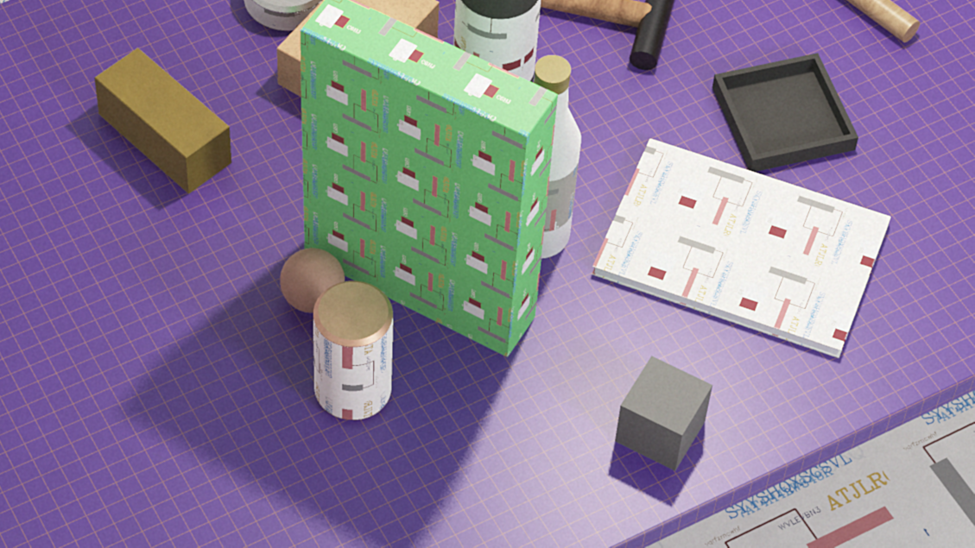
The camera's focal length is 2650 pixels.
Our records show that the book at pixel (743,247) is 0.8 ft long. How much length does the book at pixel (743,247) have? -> 0.8 ft
